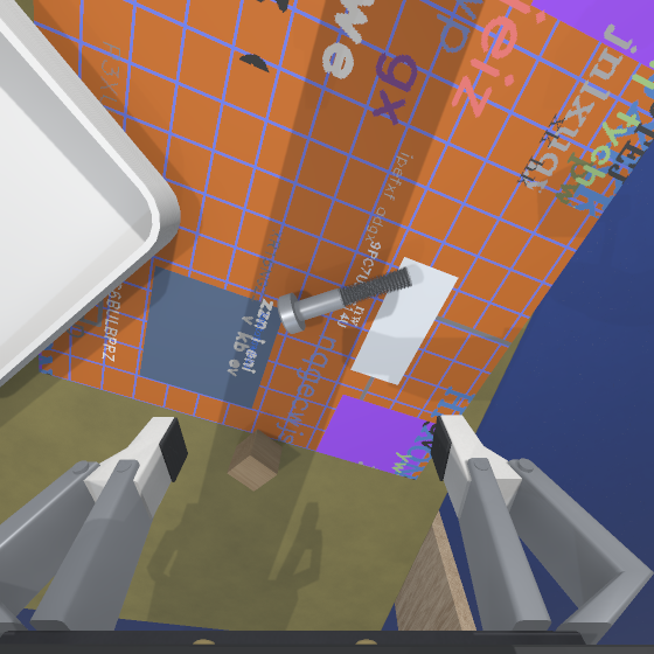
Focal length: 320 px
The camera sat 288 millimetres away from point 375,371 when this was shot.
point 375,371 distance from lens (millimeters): 288
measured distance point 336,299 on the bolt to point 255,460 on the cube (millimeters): 167
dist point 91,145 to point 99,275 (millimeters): 90
